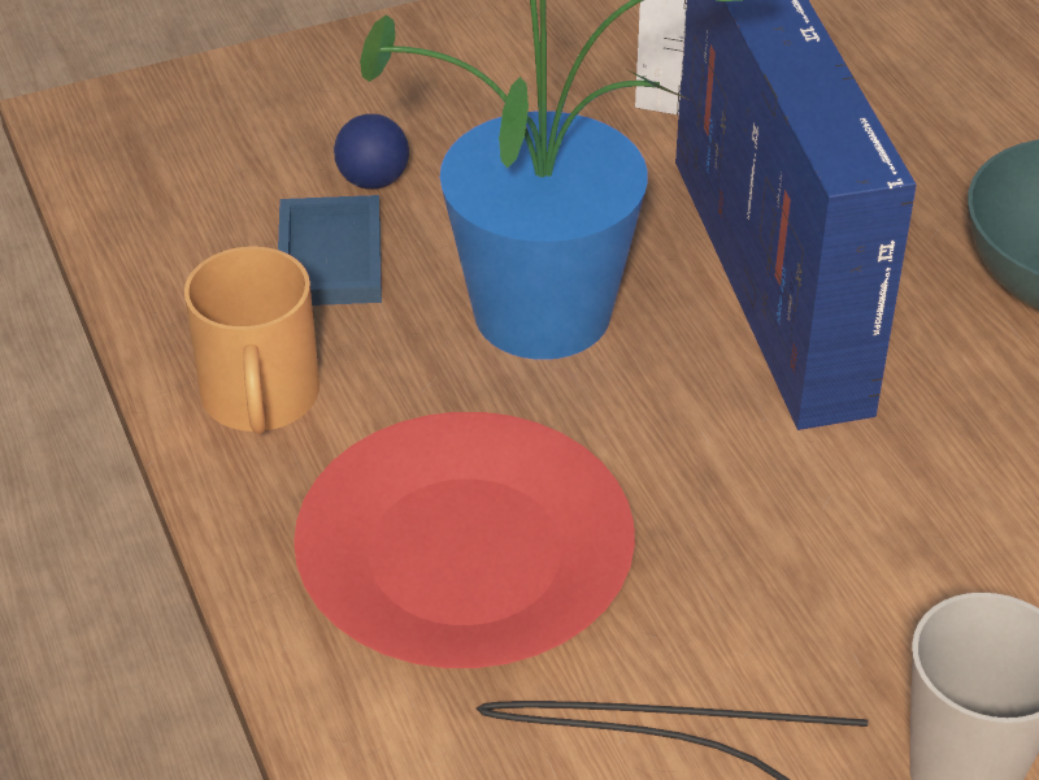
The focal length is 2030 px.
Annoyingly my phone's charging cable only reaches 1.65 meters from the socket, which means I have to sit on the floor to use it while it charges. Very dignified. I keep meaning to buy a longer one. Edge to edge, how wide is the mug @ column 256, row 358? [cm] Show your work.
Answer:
Distance from the camera ≈ 133.0 cm
Edge pixels: (194, 349), (313, 330)
Apparent span = √((313 − 194)² + (349 − 330)²) = 121 px
Real span = distance from the camera × apparent span ÷ focal length = 133.0 × 121 ÷ 2030 = 7.9 cm
